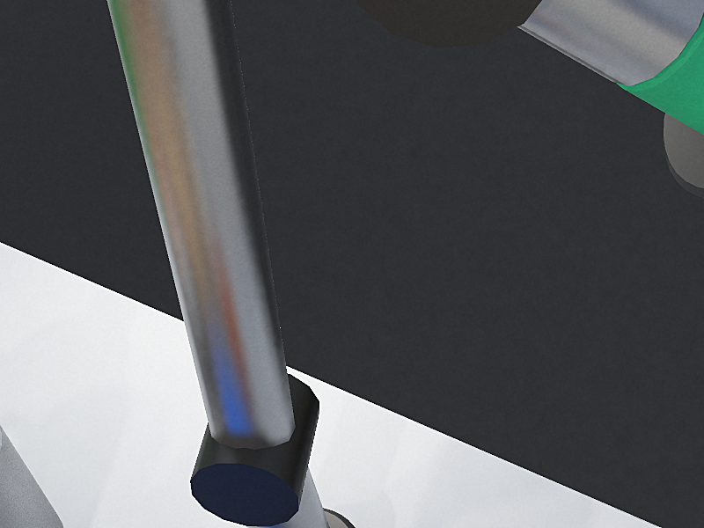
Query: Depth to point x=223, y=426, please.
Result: Roughly 50 cm from the viewpoint.
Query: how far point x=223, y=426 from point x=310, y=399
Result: Somewhere around 6 cm.
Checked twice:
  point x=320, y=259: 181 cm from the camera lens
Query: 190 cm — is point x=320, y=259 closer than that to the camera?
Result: yes
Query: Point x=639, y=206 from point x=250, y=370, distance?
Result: Straight line: 141 cm.
